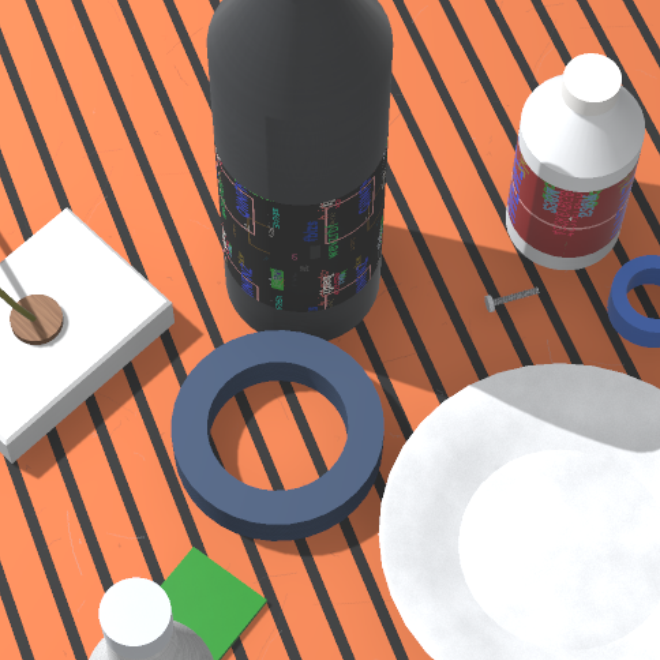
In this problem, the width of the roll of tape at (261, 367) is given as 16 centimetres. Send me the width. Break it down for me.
Actual size = 16.0 cm (from the question)
Answer: 16.0 cm
